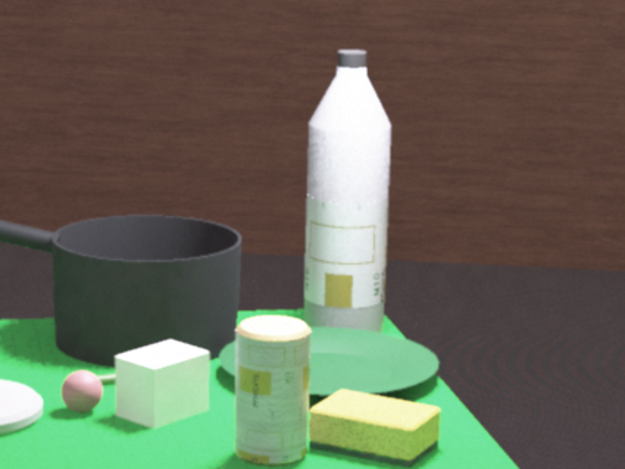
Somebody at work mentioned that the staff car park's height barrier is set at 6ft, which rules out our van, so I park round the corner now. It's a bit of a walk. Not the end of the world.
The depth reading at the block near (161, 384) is 6ft.
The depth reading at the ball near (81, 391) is 6ft.
